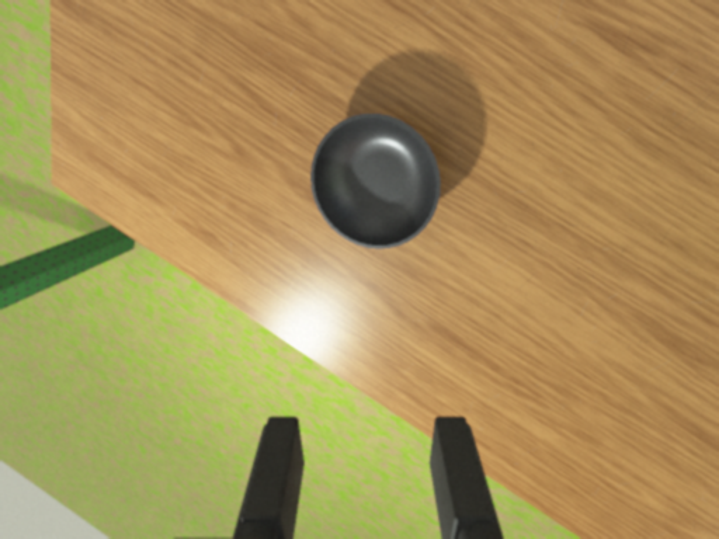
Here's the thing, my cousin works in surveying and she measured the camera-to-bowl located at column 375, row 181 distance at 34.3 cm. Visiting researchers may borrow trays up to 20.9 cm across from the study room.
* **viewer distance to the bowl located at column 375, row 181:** 34.3 cm.
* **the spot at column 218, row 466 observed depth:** 227.7 cm.
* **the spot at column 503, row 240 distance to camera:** 33.2 cm.
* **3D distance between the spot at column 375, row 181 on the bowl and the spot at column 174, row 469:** 287 cm.
